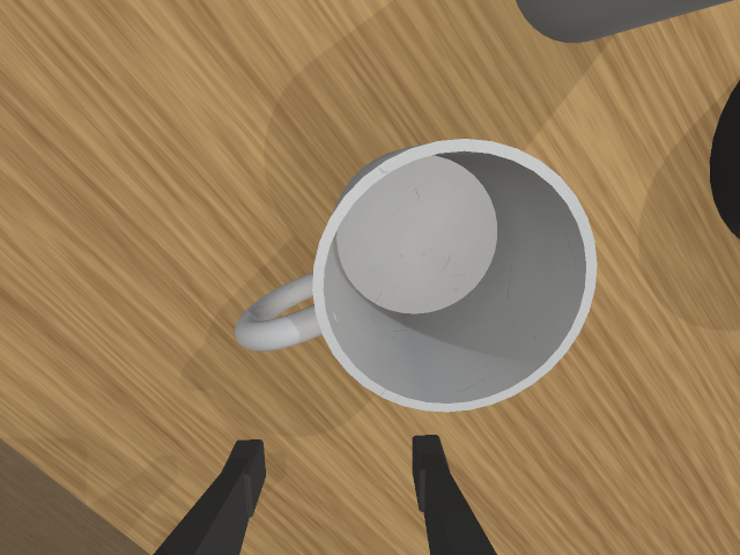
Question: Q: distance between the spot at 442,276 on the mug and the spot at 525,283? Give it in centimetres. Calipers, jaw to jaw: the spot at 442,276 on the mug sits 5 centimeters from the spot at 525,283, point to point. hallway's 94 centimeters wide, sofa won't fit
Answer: 5

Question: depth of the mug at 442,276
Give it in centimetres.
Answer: 20.6

